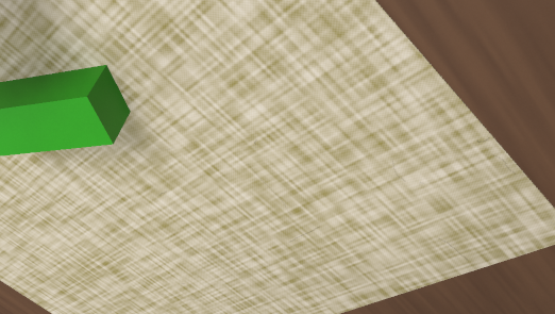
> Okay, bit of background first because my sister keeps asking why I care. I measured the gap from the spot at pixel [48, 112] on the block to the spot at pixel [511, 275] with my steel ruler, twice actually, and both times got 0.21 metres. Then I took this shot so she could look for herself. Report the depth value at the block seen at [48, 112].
0.23 metres
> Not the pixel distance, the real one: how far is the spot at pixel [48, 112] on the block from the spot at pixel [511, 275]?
0.21 metres
